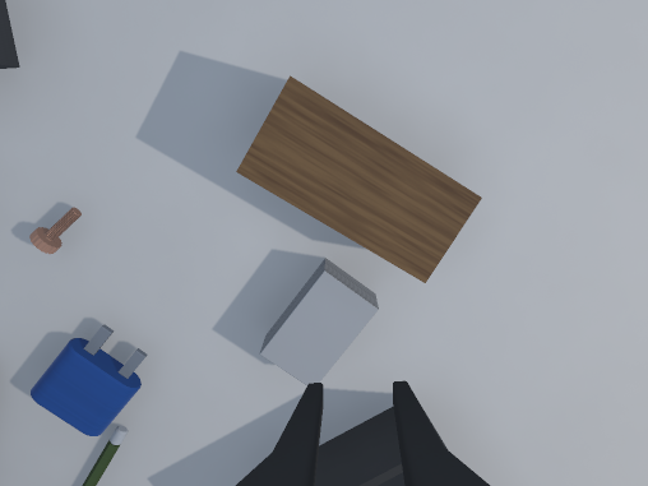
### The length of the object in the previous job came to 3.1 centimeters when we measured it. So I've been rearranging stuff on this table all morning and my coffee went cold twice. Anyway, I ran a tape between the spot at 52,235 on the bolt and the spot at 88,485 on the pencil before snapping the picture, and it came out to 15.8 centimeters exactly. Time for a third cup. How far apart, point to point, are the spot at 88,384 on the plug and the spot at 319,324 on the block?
~13.6 centimeters

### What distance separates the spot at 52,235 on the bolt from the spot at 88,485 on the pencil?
15.8 centimeters

